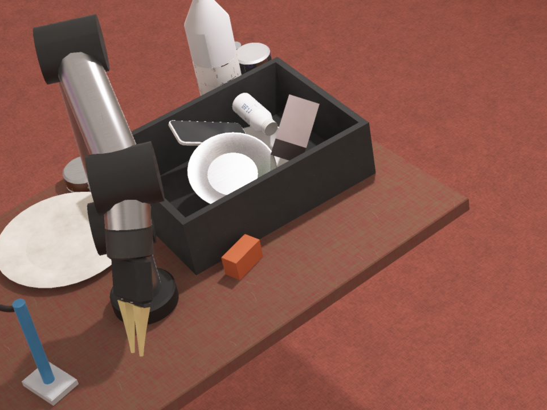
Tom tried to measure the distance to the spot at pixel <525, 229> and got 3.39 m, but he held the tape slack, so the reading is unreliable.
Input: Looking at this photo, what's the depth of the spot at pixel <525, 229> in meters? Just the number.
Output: 3.47
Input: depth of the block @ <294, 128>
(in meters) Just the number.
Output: 2.37
